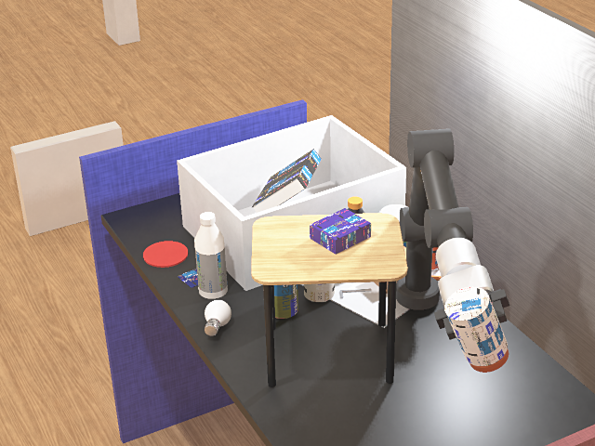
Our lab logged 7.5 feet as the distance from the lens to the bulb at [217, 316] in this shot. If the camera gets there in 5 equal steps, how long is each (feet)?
1.5 feet
